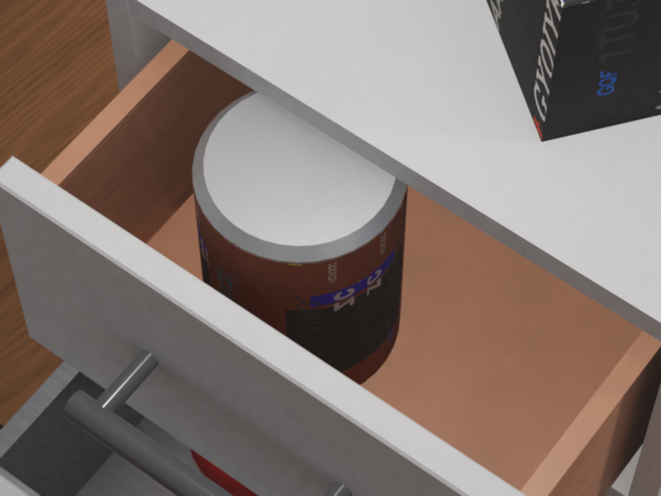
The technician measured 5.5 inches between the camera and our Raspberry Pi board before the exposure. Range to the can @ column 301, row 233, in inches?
27.4

